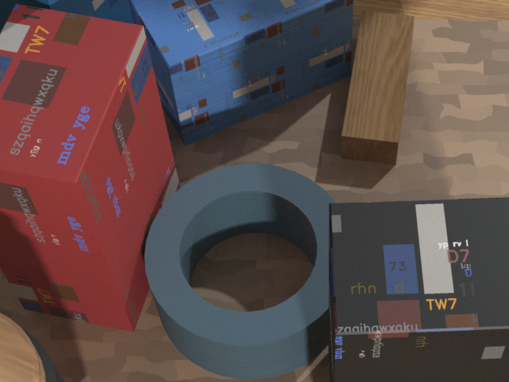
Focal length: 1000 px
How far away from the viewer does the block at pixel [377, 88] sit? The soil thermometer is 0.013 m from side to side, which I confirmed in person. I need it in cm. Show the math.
Physical size ≈ 3.6 cm
Endpoints: (350, 83), (405, 91)
Size in pixels = sqrt((405 - 350)^2 + (91 - 83)^2) = 56 px
Depth = focal length * physical size / size in pixels = 1000 * 3.6 / 56 = 64.3 cm
